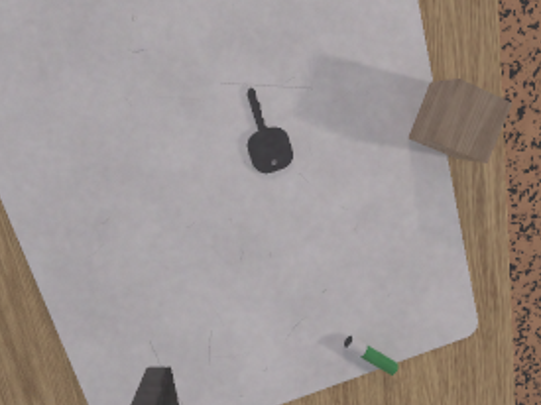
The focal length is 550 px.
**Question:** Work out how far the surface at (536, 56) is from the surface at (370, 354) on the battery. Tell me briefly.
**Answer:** Straight line: 89.9 cm.

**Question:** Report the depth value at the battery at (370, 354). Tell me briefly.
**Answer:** Depth: 38.1 cm.

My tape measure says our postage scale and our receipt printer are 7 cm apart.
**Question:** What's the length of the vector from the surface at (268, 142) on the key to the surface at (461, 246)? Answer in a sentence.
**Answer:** The distance is about 16.1 cm.

